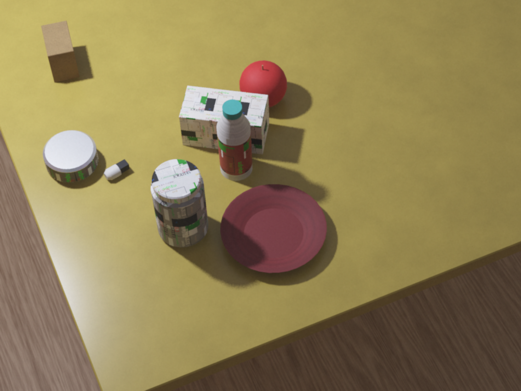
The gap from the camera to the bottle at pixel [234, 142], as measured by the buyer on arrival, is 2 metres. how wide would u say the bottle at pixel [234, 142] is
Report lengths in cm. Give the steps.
Distance ~ 200.0 cm (from the question)
Edge pixels: (217, 141), (251, 139)
Apparent size = sqrt((251 - 217)**2 + (141 - 139)**2) = 34 px
Focal length ~ 1180 px
True size = distance * apparent size / focal length = 200.0 * 34 / 1180 = 5.8 cm
